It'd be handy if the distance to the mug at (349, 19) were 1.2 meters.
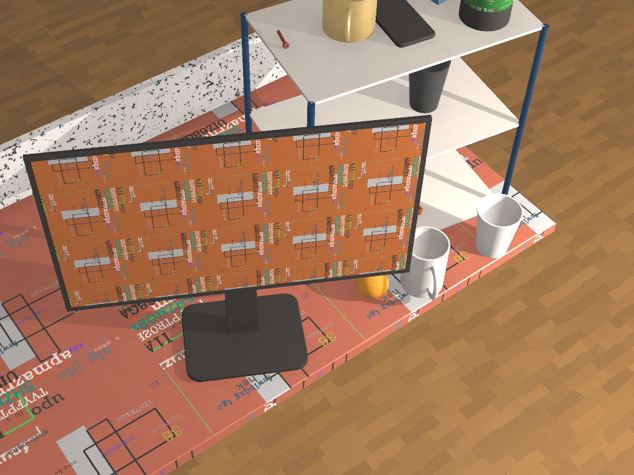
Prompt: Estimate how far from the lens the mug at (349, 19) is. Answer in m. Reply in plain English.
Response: Maybe 1.6 meters.

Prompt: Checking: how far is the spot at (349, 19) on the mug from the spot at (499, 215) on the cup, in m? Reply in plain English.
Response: 0.57 meters or so.

